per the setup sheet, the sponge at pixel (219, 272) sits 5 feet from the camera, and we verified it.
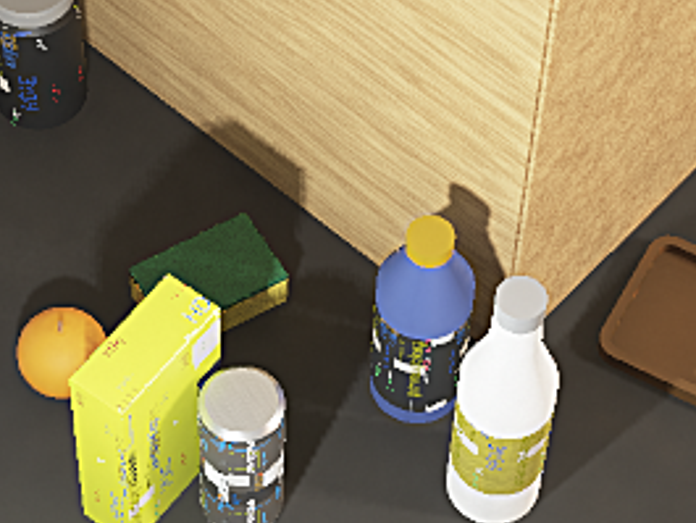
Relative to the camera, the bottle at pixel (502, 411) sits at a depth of 5 feet.
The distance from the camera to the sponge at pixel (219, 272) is 5 feet.
